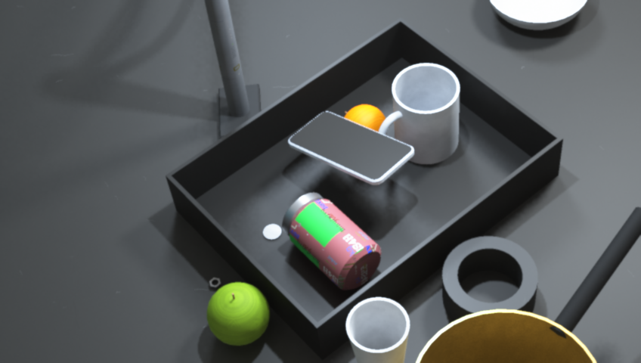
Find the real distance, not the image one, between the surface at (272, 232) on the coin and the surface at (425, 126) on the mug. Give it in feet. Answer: 0.8
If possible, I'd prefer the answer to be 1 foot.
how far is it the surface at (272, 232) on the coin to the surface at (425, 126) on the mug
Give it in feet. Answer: 0.8
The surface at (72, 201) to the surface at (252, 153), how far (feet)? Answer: 0.8
